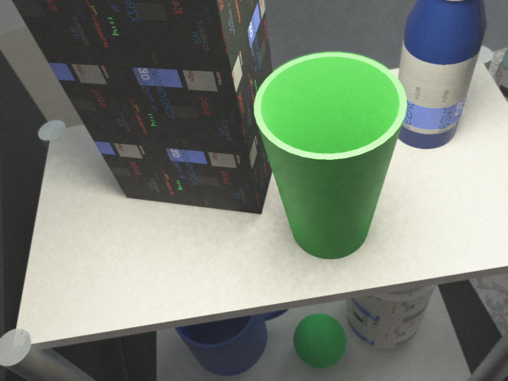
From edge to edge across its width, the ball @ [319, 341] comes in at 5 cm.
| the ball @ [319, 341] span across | 5 cm |
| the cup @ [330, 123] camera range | 25 cm |
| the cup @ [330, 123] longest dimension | 9 cm |
